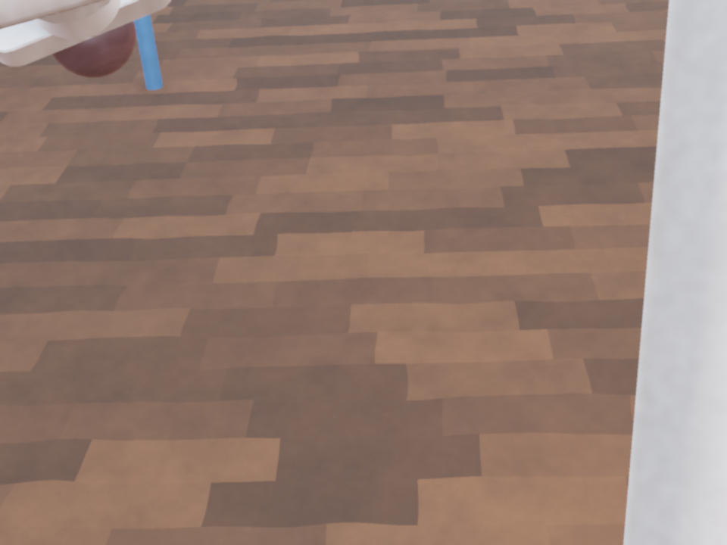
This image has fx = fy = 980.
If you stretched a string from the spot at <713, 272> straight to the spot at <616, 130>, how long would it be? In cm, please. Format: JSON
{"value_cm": 111.4}
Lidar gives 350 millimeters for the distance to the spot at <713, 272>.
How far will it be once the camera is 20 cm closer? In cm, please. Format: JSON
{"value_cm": 15}
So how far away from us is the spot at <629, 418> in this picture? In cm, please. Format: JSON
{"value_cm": 89.7}
